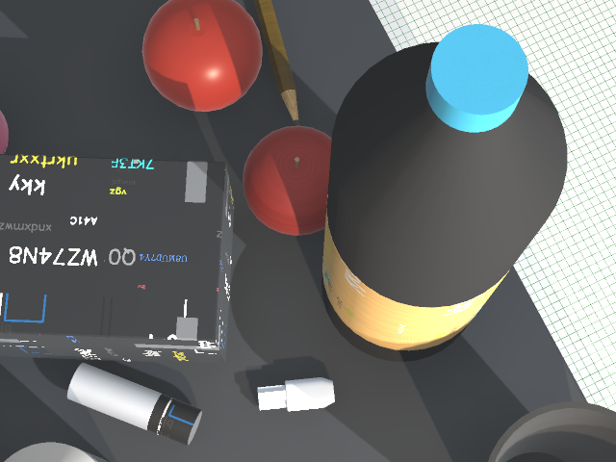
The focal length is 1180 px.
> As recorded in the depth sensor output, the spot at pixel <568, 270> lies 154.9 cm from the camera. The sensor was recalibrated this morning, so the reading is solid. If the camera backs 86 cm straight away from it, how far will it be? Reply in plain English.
Going by the figure you gave, it's 240.9 cm.
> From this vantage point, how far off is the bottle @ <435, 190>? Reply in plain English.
The depth of the bottle @ <435, 190> is 40.2 cm.
